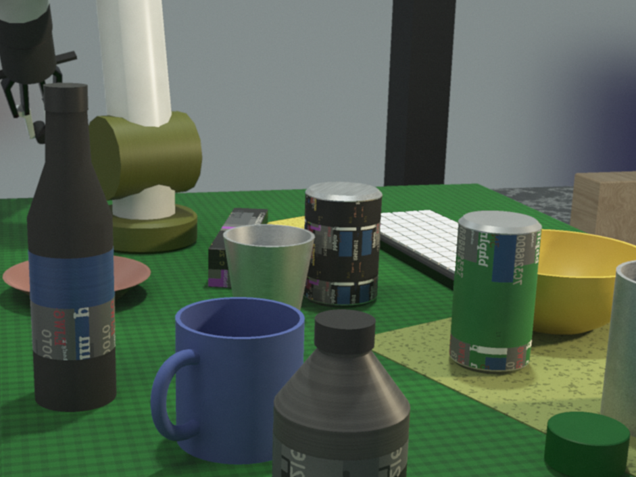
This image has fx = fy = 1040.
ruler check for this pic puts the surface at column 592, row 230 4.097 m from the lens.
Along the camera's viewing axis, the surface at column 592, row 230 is 4.097 m out.
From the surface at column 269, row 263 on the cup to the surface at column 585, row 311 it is 0.377 m.
